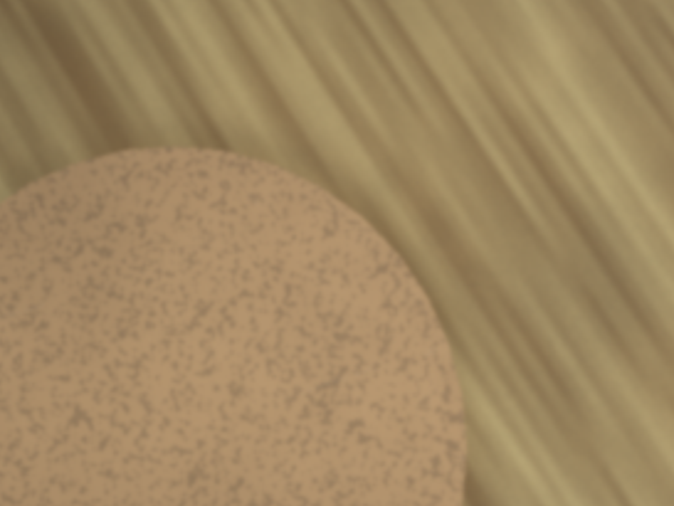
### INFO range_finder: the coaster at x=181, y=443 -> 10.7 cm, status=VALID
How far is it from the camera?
10.7 cm

